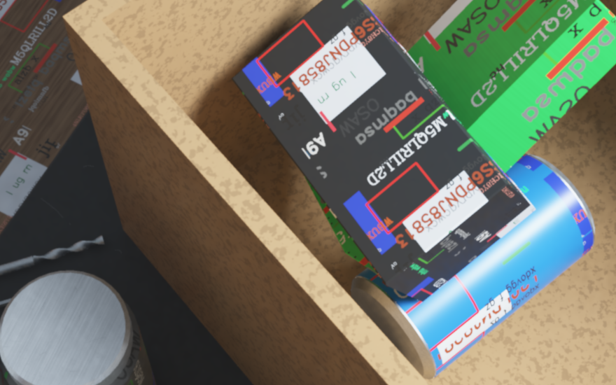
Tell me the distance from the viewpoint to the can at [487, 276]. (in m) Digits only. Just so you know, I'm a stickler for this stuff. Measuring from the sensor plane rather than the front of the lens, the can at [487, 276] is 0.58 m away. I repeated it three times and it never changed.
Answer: 0.58
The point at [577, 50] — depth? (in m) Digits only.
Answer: 0.538
